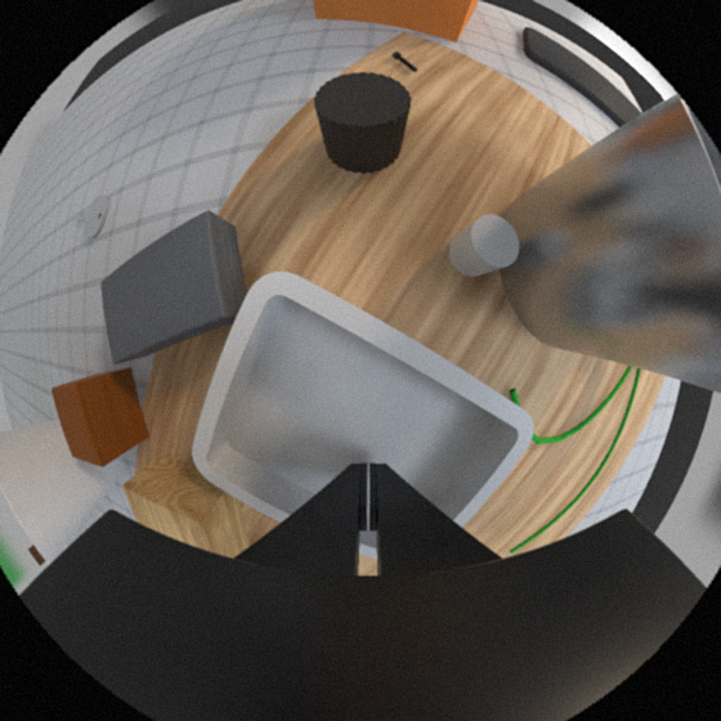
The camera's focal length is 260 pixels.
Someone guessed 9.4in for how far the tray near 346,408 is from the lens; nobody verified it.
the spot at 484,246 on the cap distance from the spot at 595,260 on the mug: 1.3in.
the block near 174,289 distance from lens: 2.7in.
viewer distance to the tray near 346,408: 3.7in.
